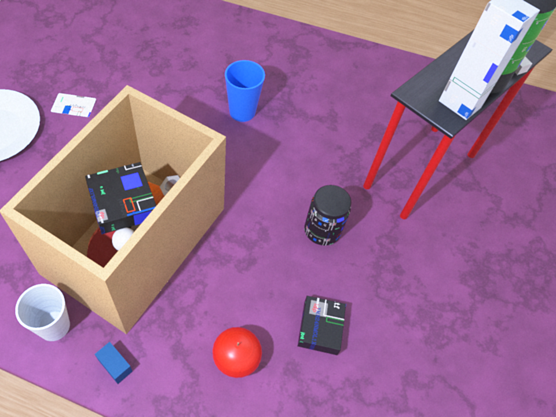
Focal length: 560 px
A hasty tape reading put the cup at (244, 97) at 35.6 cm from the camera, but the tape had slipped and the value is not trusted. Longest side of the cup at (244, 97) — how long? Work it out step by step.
Depth ~ 115.0 cm
Edges: (243, 60), (250, 119)
Span in the image = sqrt((250 - 243)**2 + (119 - 60)**2) = 59 px
Physical span = depth * span in the image / focal length = 115.0 * 59 / 560 = 12.1 cm
